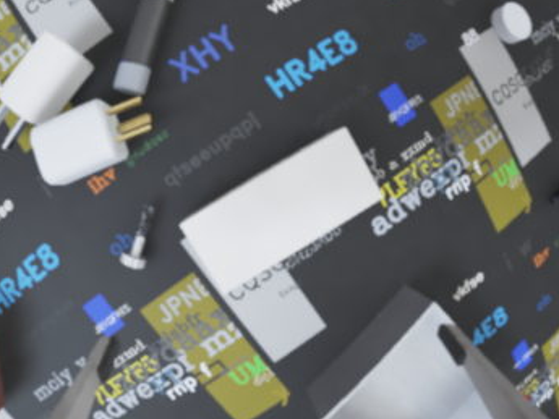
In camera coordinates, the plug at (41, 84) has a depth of 0.141 m.
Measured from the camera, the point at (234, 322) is 0.191 m away.
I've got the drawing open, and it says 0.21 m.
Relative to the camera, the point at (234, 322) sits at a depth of 0.21 m.
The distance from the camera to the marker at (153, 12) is 0.176 m.
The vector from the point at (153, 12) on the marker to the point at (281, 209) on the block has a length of 0.115 m.
